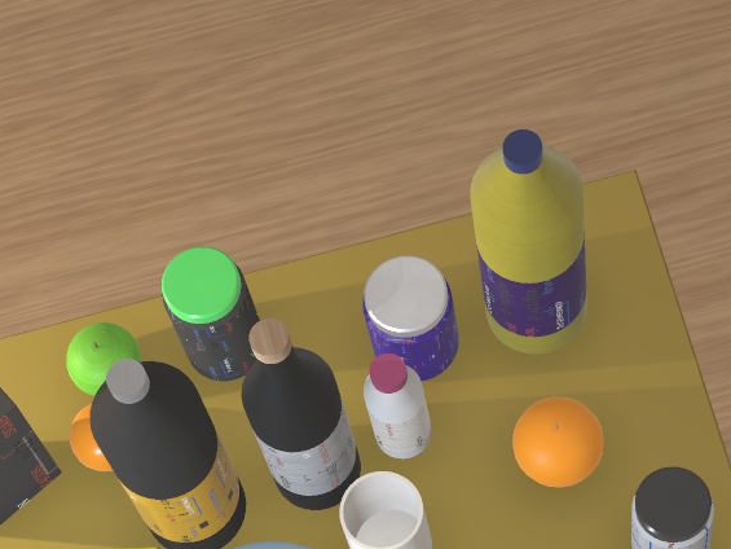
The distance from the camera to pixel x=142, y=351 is 2.1 m.
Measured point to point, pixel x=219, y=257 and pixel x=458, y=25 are 1.02 m apart.
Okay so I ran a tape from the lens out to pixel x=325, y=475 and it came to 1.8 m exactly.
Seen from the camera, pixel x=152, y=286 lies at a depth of 2.6 m.
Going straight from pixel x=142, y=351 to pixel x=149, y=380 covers 0.31 m.
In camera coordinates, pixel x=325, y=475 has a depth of 1.8 m.
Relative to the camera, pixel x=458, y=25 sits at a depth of 2.7 m.
